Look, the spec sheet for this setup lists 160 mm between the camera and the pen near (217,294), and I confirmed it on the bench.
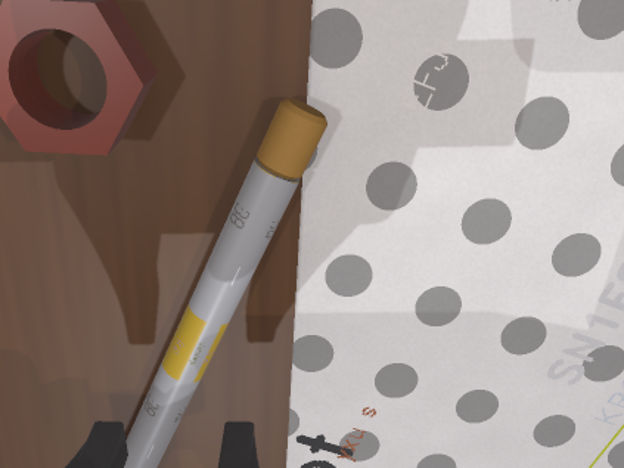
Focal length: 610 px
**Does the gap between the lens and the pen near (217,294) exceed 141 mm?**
yep

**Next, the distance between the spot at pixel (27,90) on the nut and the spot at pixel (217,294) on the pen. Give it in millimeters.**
approximately 67 mm

